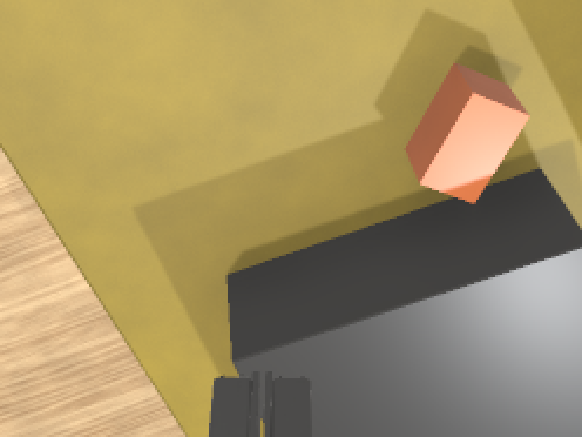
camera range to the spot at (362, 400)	395 mm
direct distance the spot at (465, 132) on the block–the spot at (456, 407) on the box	120 mm
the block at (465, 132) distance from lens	367 mm
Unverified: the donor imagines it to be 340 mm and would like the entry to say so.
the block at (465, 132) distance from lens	367 mm
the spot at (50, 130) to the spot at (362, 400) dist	173 mm
